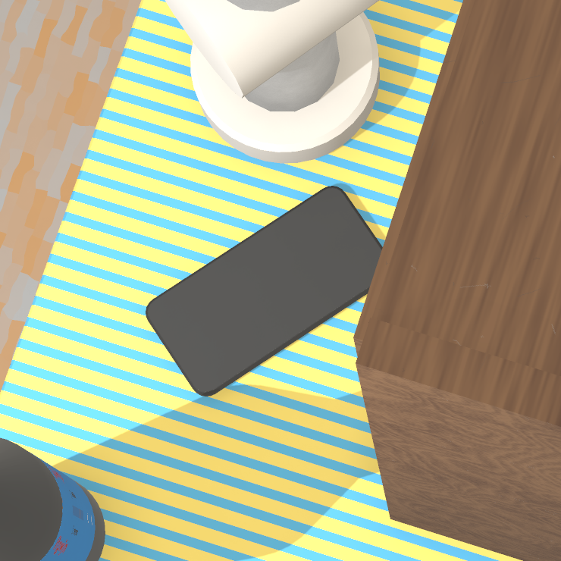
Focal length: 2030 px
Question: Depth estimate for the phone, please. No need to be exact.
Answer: about 1.3 m

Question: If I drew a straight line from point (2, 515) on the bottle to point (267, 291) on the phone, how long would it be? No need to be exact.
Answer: about 0.29 m

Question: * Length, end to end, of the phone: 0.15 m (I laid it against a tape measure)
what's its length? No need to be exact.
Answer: 0.15 m

